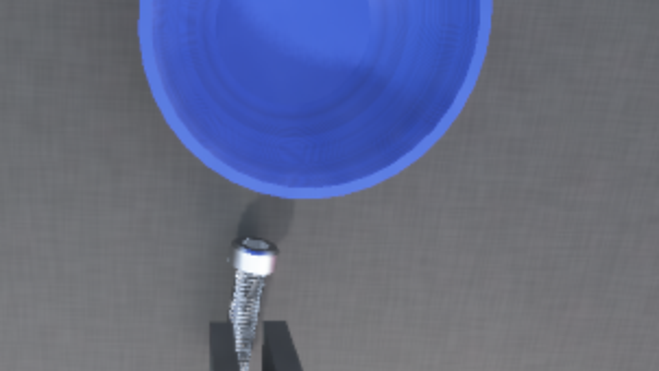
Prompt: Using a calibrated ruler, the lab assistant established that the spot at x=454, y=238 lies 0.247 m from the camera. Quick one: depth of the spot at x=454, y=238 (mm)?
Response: 247 mm

